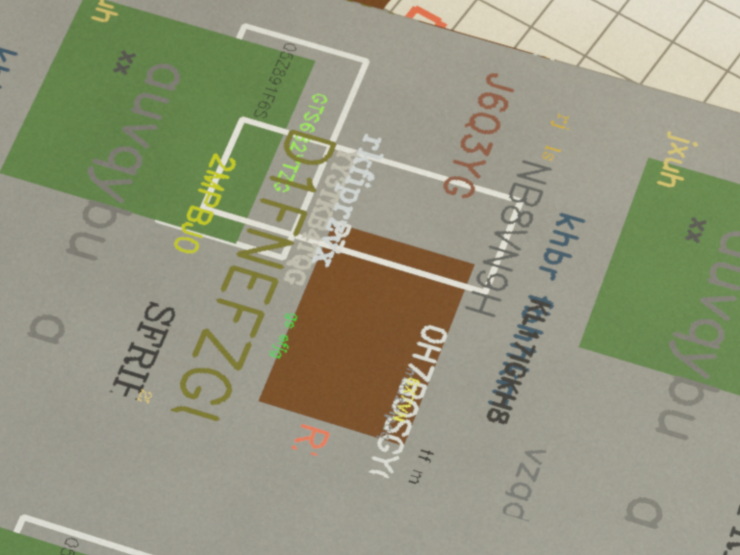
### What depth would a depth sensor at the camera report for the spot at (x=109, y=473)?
Approximately 0.564 m.

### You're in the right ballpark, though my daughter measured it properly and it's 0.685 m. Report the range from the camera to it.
The depth is 0.685 m.

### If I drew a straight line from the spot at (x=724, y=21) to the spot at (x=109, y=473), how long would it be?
I get 0.173 m.

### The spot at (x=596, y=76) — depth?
The camera is 0.736 m from the spot at (x=596, y=76).

